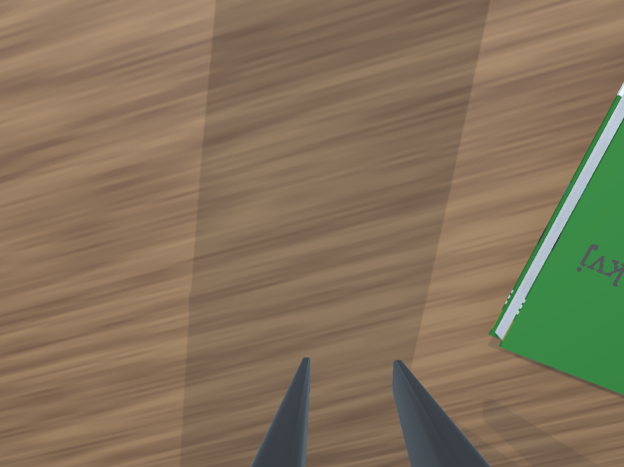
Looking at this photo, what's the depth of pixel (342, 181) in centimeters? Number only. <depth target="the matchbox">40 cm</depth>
17

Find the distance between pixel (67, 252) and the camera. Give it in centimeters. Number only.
18

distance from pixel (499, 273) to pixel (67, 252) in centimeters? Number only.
18

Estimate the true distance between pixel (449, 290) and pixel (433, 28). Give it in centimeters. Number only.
10

